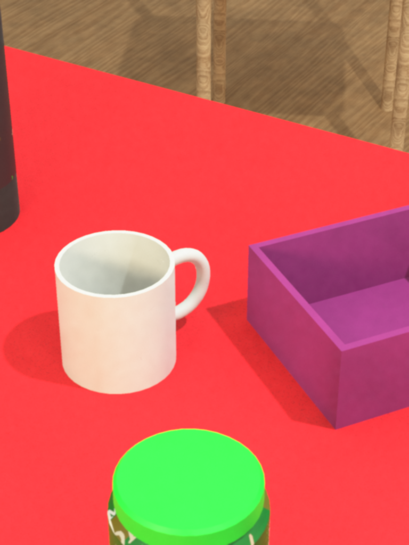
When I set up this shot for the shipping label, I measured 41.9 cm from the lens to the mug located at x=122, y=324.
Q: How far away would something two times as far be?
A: Going by the figure you gave, it's 83.8 cm.
